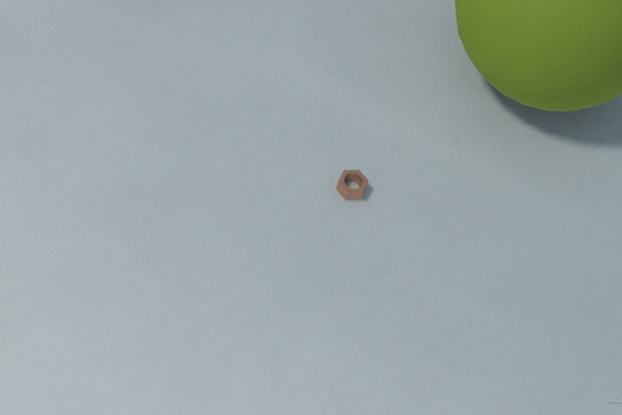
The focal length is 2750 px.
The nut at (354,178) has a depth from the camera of 97.9 centimetres.
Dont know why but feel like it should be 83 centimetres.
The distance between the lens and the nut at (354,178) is 97.9 centimetres.
